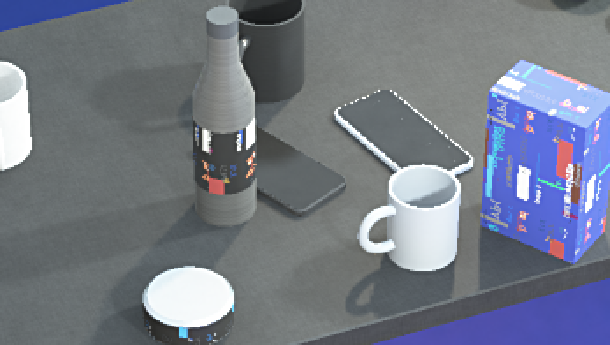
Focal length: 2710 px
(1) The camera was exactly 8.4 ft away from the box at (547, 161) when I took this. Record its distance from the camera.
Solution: 8.4 ft.
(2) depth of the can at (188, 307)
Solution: 8.2 ft.
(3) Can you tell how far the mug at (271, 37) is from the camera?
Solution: 9.1 ft.
